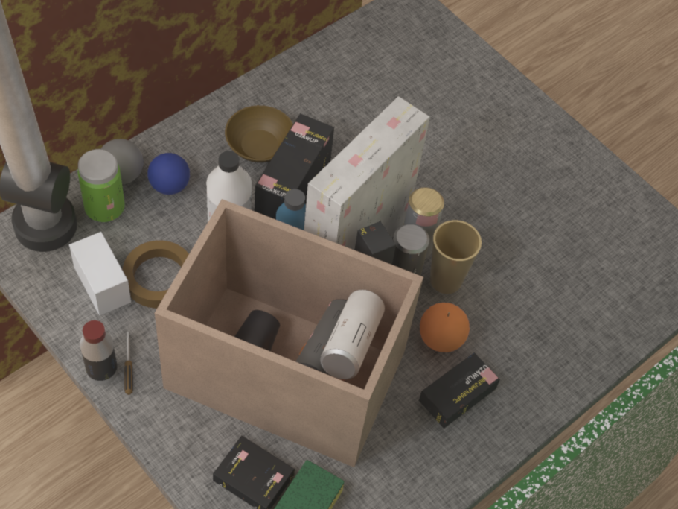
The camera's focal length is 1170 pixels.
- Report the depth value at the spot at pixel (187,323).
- Close to 151 cm.
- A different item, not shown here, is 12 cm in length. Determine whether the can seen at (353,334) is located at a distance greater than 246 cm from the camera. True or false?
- false
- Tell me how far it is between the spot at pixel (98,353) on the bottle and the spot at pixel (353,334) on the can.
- Somewhere around 36 cm.
